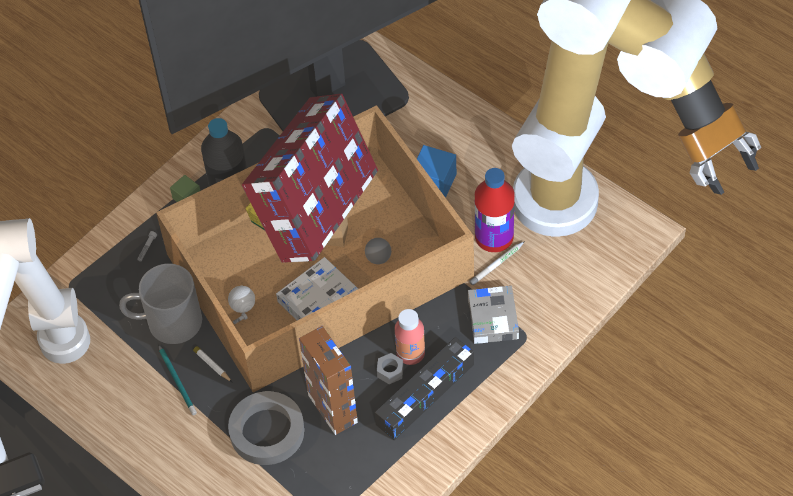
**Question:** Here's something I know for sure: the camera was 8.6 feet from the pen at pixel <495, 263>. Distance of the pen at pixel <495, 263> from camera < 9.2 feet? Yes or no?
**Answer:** yes

